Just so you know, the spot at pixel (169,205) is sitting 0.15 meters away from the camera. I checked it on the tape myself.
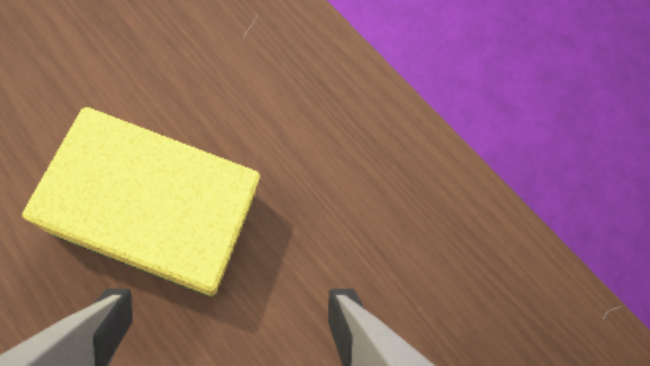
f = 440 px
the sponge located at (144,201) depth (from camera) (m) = 0.148
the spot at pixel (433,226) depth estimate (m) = 0.202
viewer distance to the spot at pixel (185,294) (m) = 0.168
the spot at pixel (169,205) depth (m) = 0.15
